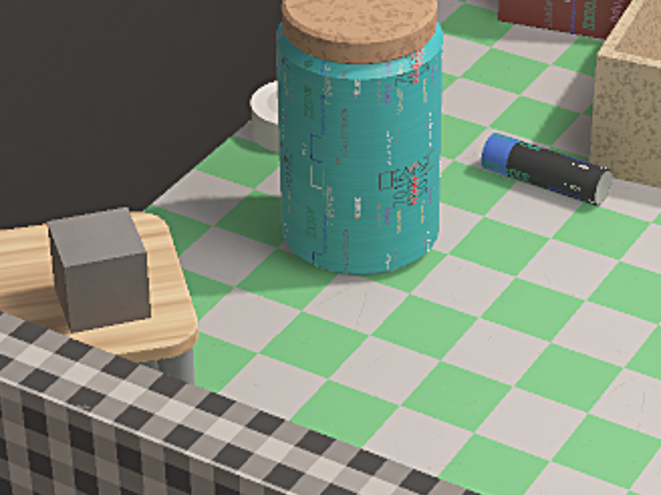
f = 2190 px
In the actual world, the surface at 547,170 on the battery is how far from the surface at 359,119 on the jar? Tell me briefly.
Just about 152 millimeters.
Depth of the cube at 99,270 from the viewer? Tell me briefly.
896 millimeters from the camera.
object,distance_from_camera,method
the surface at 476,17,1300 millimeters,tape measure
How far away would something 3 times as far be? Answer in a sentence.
It works out to 3900 millimeters.
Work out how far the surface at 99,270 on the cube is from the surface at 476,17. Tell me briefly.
Straight line: 491 millimeters.
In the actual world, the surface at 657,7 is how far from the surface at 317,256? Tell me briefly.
Straight line: 257 millimeters.
